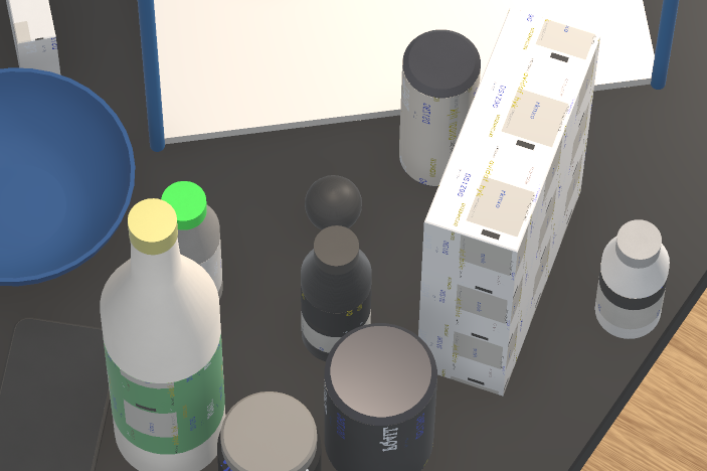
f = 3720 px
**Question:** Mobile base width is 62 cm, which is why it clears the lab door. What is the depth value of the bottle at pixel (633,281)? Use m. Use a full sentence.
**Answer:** Relative to the camera, the bottle at pixel (633,281) sits at a depth of 2.49 meters.

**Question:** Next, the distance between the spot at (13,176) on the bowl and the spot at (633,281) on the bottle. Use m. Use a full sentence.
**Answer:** A string stretched from the spot at (13,176) on the bowl to the spot at (633,281) on the bottle would measure 0.45 meters.

